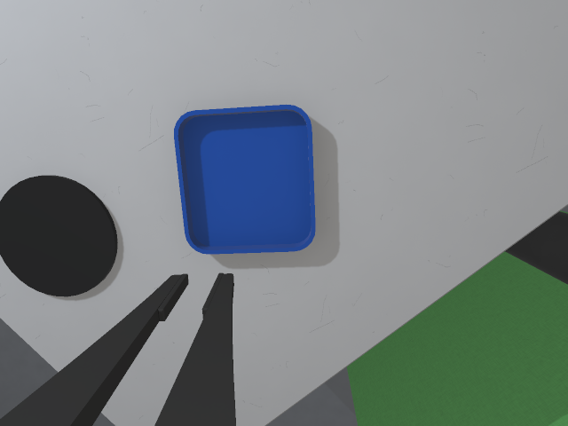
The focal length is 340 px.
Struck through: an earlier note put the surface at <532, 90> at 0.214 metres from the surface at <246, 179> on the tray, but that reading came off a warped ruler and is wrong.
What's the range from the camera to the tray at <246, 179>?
~0.244 metres.

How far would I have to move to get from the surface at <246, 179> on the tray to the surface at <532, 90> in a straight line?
~0.201 metres.

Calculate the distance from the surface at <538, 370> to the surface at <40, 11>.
~0.745 metres.

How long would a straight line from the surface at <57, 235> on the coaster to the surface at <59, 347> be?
~0.1 metres.

